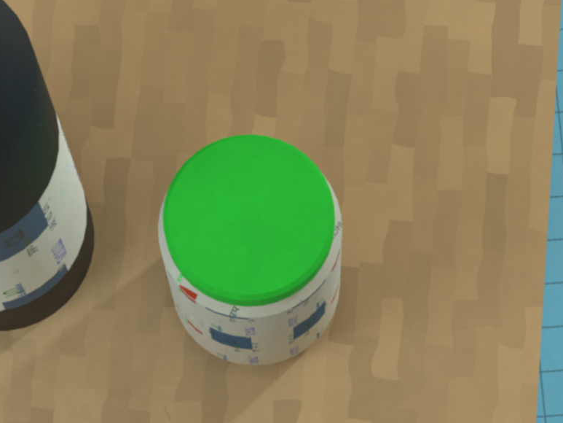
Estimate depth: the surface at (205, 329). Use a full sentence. In camera coordinates, the surface at (205, 329) has a depth of 1.025 m.
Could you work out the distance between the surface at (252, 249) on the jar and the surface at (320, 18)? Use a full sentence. The 3D distance between the surface at (252, 249) on the jar and the surface at (320, 18) comes to 0.194 m.
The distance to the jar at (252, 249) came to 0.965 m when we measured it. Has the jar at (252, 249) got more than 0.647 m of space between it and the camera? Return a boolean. True
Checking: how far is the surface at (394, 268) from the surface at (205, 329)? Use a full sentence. A string stretched from the surface at (394, 268) to the surface at (205, 329) would measure 0.11 m.
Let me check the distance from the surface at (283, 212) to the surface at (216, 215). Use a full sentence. The distance from the surface at (283, 212) to the surface at (216, 215) is 0.028 m.
